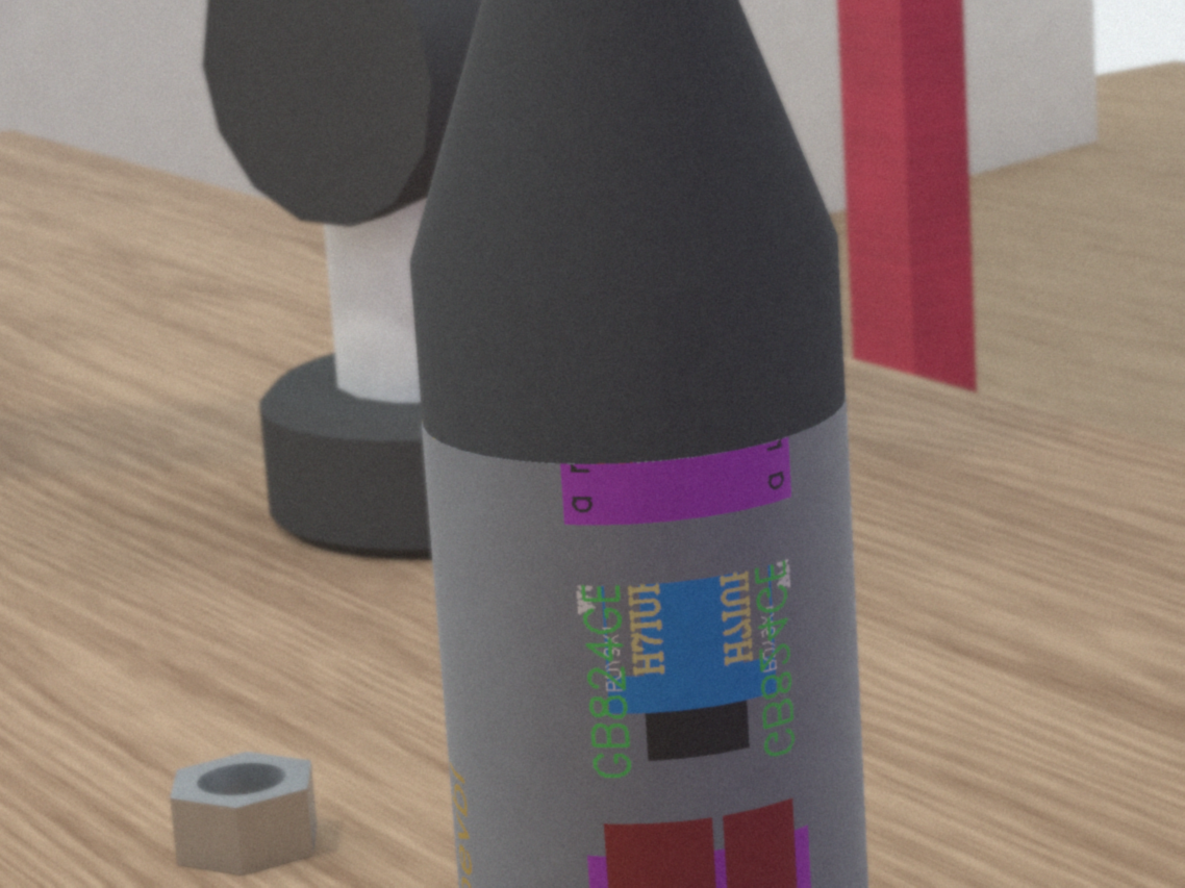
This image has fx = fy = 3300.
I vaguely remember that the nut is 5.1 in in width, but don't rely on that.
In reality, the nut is 1.1 in wide.
